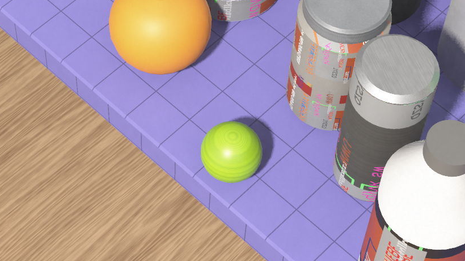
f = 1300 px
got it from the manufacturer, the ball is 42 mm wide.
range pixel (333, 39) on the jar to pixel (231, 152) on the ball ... 106 mm
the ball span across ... 42 mm
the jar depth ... 848 mm
